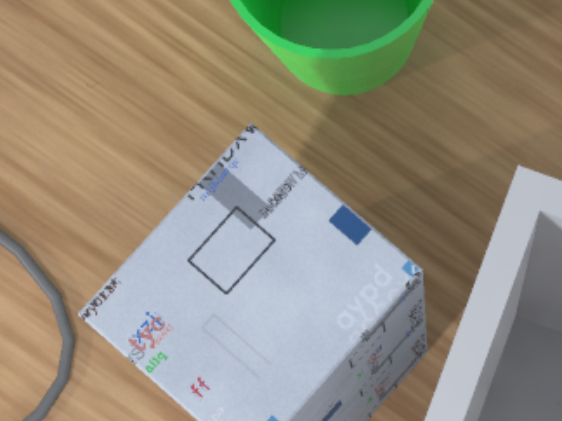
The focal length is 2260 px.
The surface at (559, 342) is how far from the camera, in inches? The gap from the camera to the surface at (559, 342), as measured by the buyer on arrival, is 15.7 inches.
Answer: Seen from the camera, the surface at (559, 342) lies at a depth of 15.7 inches.
